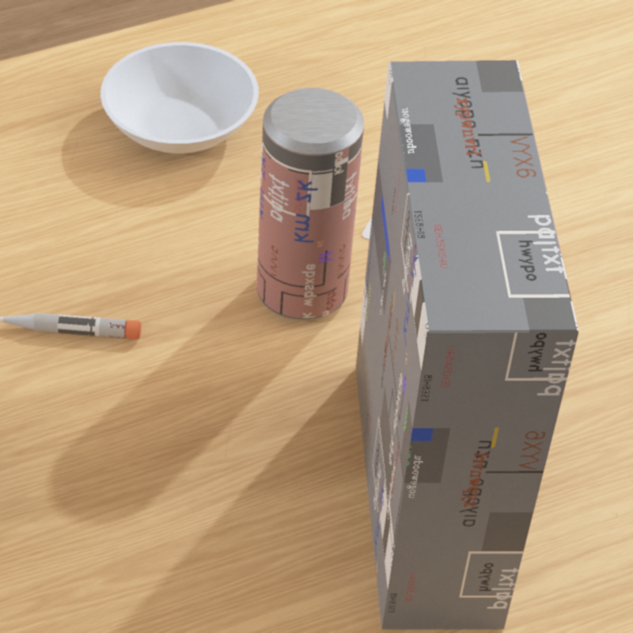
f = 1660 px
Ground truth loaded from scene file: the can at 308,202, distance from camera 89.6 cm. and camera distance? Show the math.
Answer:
Distance = 89.6 cm (from the question)
Answer: 89.6 cm
